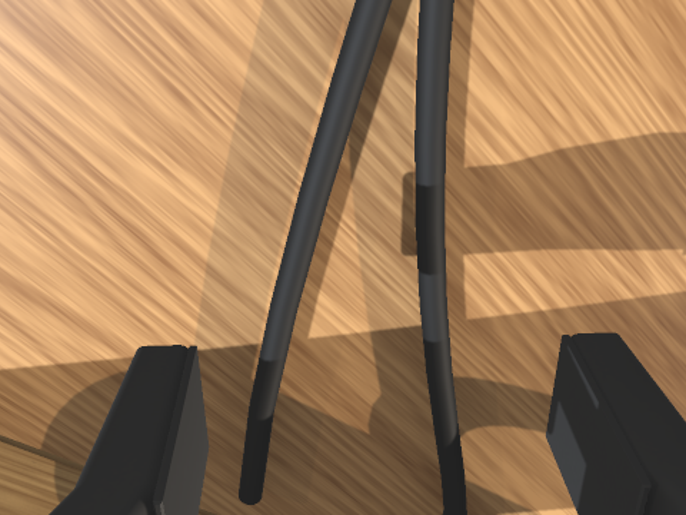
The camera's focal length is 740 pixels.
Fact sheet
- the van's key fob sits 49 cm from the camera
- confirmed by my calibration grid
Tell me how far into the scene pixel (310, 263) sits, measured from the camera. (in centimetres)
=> 17.9
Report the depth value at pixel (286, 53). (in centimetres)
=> 15.4
